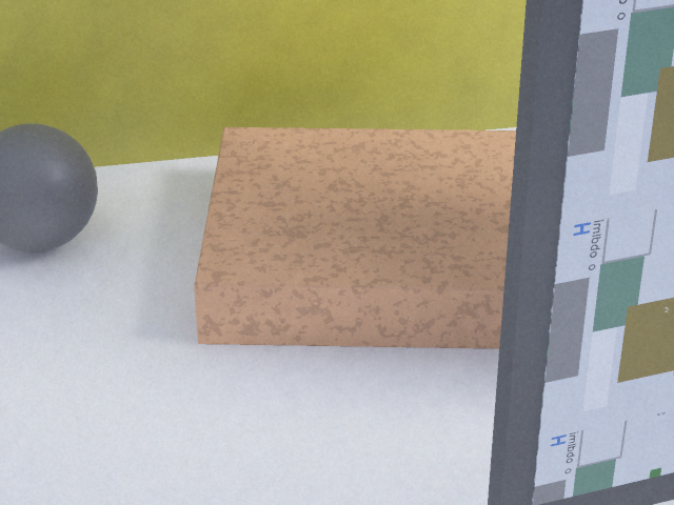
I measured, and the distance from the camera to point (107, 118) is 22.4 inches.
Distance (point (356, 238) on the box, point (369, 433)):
3 inches
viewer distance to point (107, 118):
22.4 inches
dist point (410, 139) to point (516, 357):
10.6 inches
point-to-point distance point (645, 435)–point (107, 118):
12.4 inches
